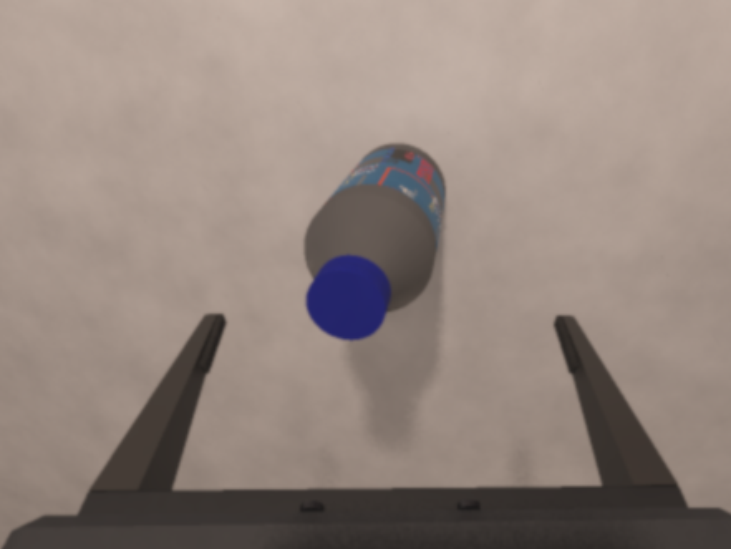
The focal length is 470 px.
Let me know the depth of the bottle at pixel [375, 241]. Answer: 184 mm.
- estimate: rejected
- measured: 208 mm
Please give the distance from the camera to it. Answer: 208 mm.
